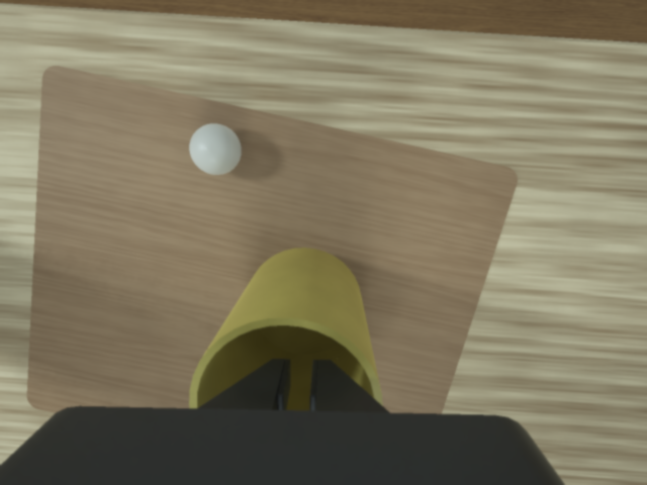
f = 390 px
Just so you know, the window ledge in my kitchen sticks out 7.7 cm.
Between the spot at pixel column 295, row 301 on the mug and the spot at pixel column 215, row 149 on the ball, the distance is 10 cm.
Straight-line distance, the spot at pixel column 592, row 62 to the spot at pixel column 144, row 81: 25.7 cm.
